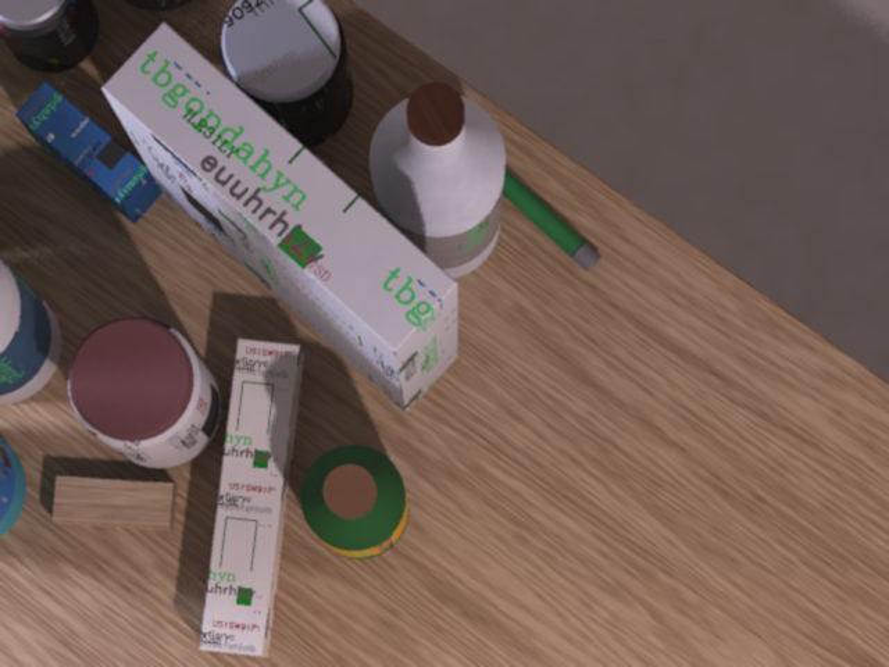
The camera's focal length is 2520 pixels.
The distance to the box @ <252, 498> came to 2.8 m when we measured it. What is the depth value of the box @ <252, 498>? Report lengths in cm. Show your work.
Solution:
Depth ≈ 280.0 cm (as stated)
No estimate is needed, so the answer is 280.0 cm.
